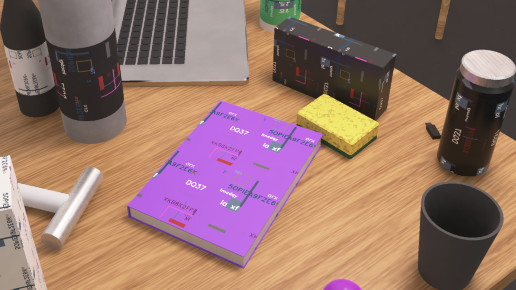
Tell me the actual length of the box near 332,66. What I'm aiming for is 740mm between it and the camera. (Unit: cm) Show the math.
Depth ≈ 91.9 cm
Opposite edges: (273, 47), (389, 88)
Size in pixels = √((389 − 273)² + (88 − 47)²) = 123 px
Focal length ≈ 660 px
Physical size = depth × size in pixels ÷ focal length = 91.9 × 123 ÷ 660 = 17.1 cm
